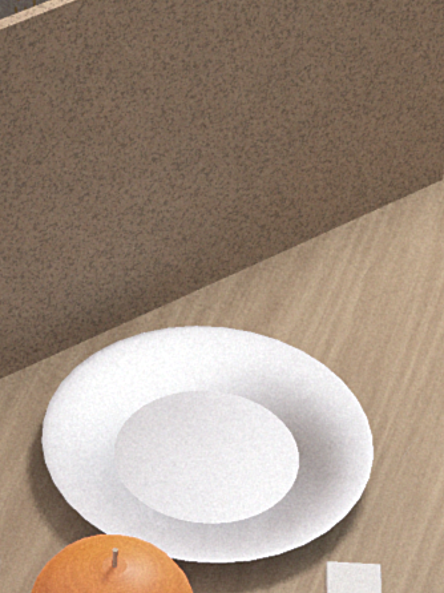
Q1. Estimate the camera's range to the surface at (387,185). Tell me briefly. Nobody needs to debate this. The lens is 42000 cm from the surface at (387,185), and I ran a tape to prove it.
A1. 42000 cm can't be right. It looks like about 163 cm.

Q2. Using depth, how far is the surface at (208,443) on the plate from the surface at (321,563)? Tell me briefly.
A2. roughly 9 cm

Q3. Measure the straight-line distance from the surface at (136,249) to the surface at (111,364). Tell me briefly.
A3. About 6 cm apart.

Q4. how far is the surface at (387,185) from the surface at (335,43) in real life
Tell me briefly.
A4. Somewhere around 12 cm.

